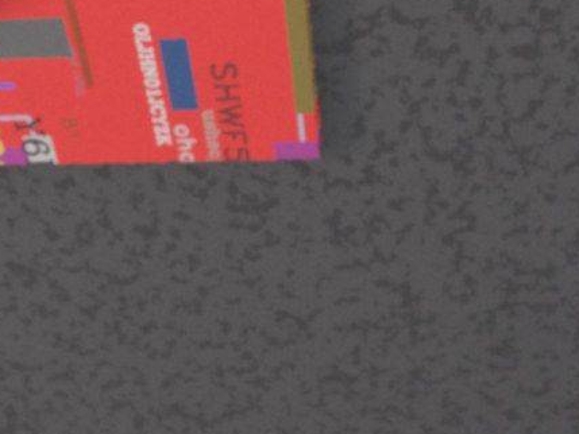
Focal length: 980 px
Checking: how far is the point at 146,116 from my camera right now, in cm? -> About 41.5 centimetres
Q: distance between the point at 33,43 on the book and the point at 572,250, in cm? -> About 25.4 centimetres
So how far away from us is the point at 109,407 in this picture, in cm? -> About 55.2 centimetres
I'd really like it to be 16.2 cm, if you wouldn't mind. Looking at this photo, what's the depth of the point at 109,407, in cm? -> About 55.2 centimetres
